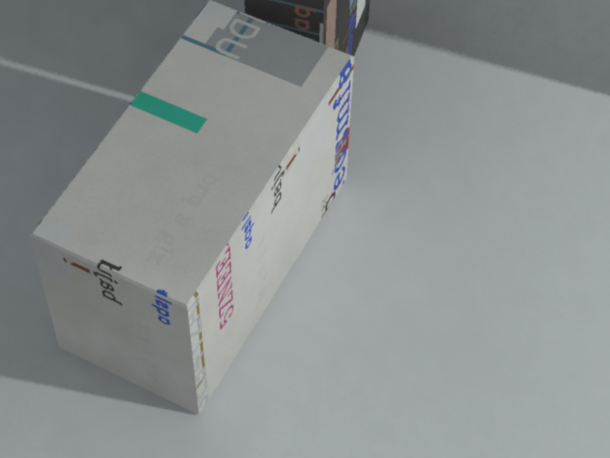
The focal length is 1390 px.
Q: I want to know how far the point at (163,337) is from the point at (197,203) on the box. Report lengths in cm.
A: Somewhere around 4.7 cm.
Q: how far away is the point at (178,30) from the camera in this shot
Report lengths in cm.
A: Maybe 61.2 cm.
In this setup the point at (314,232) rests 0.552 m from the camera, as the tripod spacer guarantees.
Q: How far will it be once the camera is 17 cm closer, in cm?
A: It works out to 38.2 cm.
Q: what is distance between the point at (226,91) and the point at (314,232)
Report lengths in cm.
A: Straight line: 8.3 cm.
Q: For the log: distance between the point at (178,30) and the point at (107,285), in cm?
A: Straight line: 18.6 cm.
